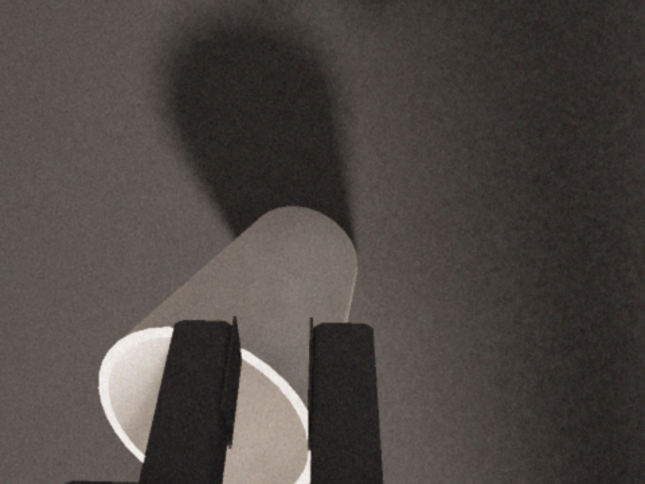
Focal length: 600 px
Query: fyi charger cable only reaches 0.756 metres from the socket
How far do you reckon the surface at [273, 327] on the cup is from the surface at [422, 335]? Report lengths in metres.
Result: Around 0.101 metres.
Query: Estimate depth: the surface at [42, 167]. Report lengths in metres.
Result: It's about 0.256 metres away.
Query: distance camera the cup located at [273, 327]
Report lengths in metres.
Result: It's 0.161 metres away.
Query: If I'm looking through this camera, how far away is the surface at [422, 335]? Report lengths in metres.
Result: Around 0.246 metres.
